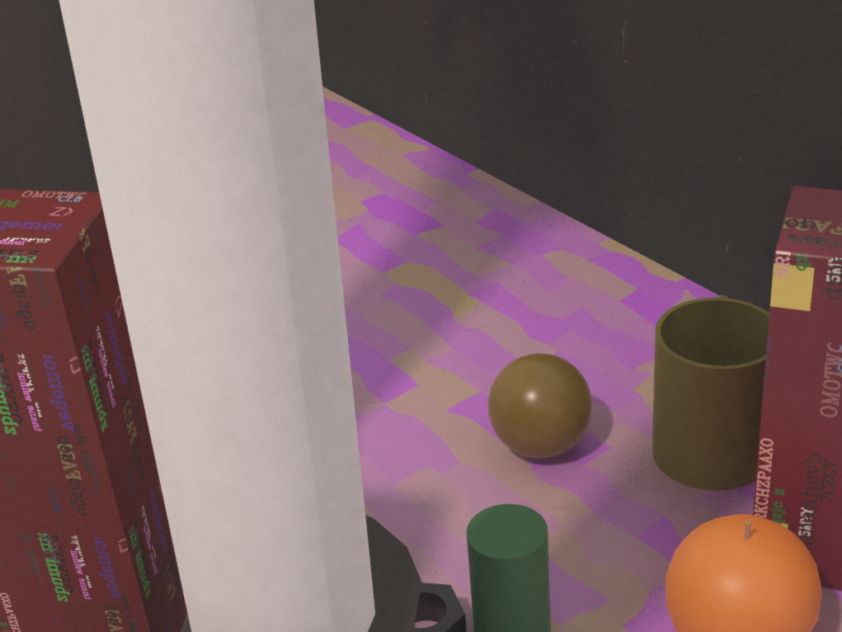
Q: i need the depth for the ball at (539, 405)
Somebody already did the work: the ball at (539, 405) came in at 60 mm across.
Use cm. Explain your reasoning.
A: Physical size = 6.0 cm (as stated)
Edge pixels: (487, 405), (591, 405)
Size in the image = 591 − 487 = 104 px
Focal length ≈ 1380 px
Depth = focal length × physical size / size in the image = 1380 × 6.0 / 104 = 79.6 cm
